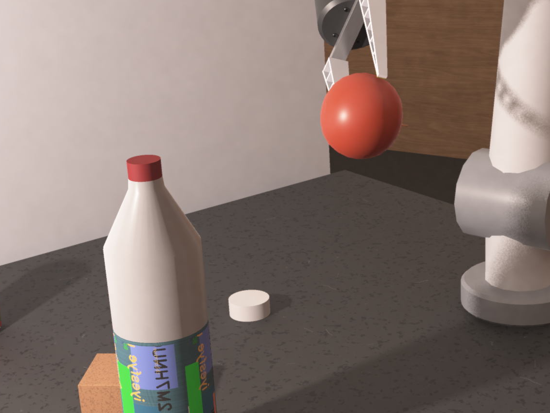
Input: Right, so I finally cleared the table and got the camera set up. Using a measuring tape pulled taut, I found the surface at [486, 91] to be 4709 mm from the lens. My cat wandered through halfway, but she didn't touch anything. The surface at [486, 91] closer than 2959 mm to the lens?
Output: no
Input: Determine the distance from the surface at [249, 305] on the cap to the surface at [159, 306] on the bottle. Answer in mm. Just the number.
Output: 411
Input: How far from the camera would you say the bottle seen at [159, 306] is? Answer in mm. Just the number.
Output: 944
